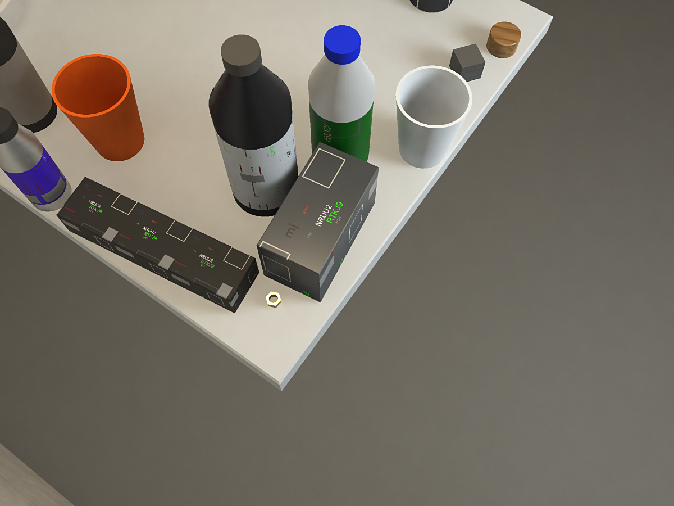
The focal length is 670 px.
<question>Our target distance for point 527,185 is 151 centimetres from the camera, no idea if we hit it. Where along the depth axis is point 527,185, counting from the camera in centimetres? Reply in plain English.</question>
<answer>Point 527,185 is at a depth of 156.3 cm.</answer>
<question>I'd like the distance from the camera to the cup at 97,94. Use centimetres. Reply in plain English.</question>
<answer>The cup at 97,94 sits 68.7 cm from the camera.</answer>
